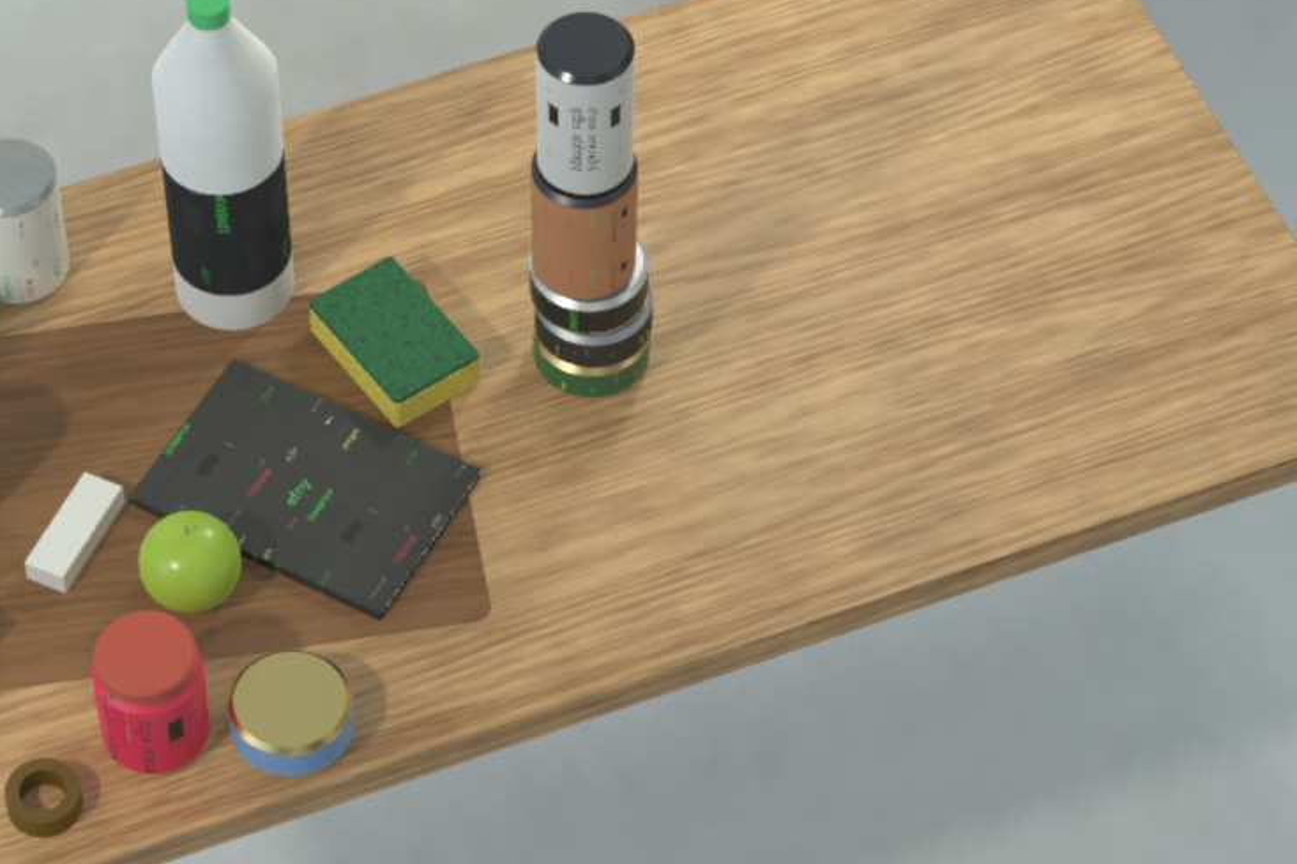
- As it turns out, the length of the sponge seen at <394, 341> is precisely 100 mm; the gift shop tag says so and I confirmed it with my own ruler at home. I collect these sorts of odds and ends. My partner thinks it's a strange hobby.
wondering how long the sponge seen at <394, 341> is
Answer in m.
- 0.1 m
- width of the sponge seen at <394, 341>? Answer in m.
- roughly 0.07 m
